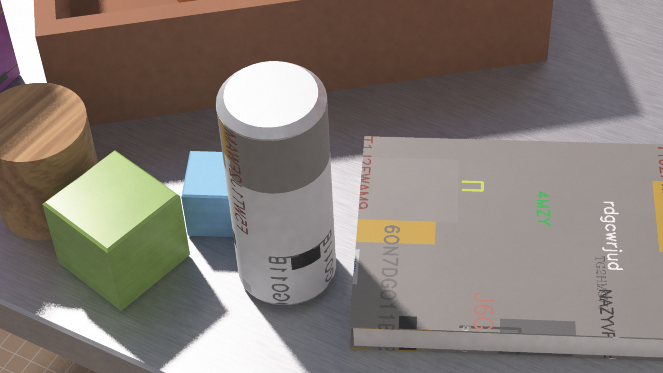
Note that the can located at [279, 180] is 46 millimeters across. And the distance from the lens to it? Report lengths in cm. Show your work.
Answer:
Physical span ≈ 4.6 cm (your figure)
Endpoints: (227, 190), (331, 176)
Span in the image = √((331 − 227)² + (190 − 176)²) = 105 px
Focal length ≈ 1450 px
Depth = focal length × physical span ÷ span in the image = 1450 × 4.6 ÷ 105 = 63.5 cm
